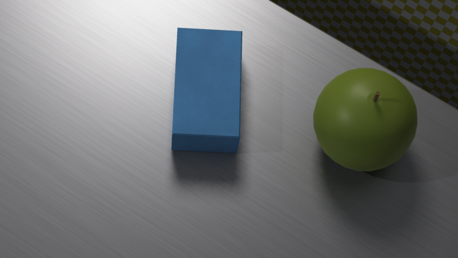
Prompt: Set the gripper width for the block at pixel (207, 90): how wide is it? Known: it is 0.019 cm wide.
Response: About 4.5 cm, going by the photo. Is 0.019 cm a typo?

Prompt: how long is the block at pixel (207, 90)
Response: Approx. 8.5 cm.

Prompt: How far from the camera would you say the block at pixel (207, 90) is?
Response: Approx. 66.1 cm.

